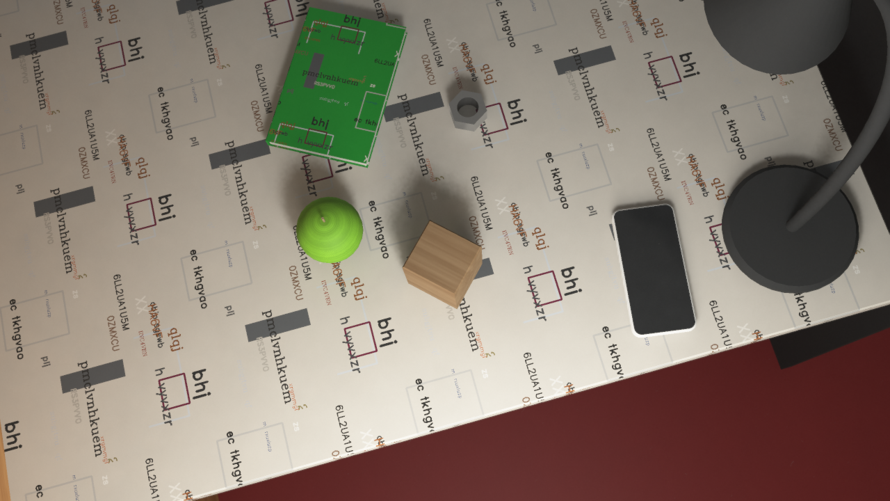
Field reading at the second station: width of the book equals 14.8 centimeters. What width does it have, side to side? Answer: 14.8 centimeters
